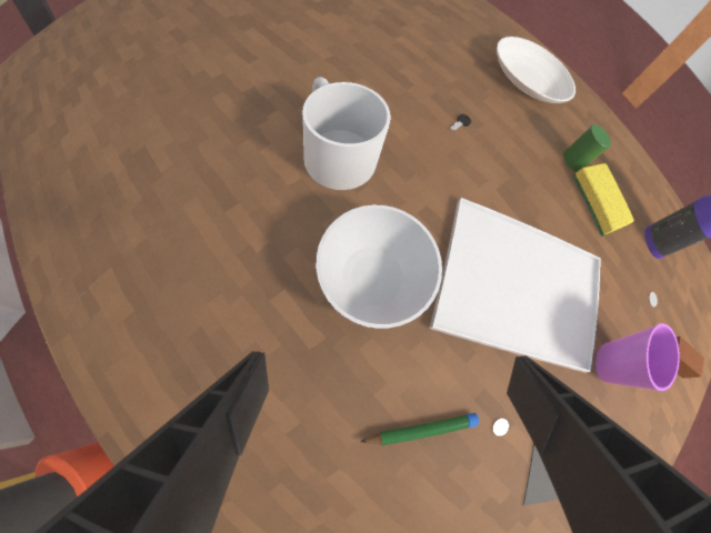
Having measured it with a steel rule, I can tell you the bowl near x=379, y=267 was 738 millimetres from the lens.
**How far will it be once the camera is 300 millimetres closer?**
438 millimetres

